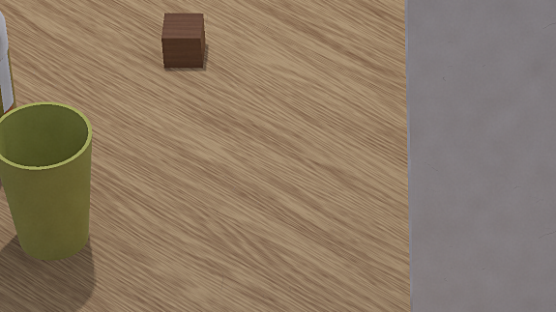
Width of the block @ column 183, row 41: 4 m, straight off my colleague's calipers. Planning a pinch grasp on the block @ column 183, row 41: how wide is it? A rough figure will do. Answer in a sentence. Roughly 4 cm. The 4 m figure must have the wrong number or unit.
